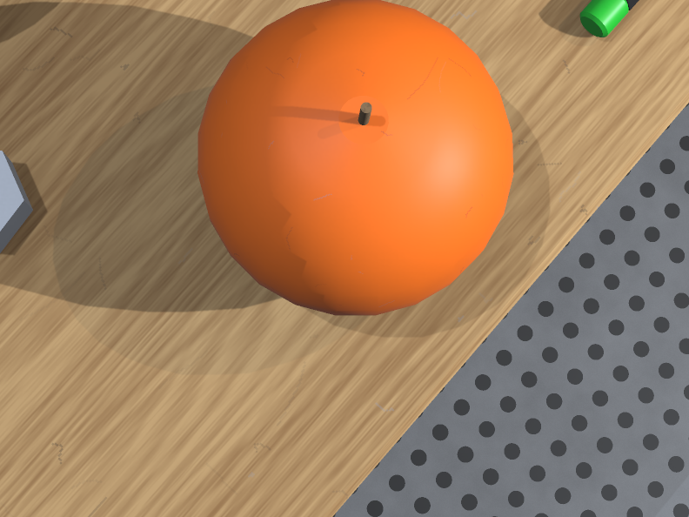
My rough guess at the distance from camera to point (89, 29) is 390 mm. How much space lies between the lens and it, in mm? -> 383
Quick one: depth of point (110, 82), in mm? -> 381
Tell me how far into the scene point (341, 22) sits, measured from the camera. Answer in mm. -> 318
